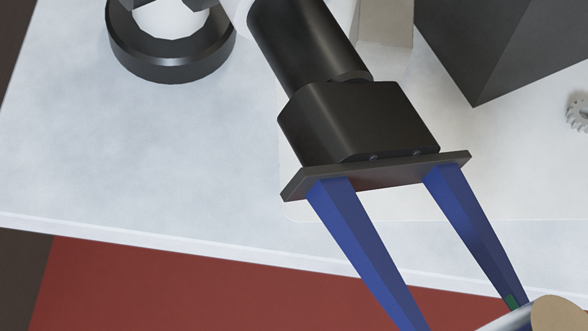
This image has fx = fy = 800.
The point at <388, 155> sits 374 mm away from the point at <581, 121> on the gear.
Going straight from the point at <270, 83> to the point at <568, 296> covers 367 mm.
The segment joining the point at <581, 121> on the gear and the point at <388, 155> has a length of 374 mm.
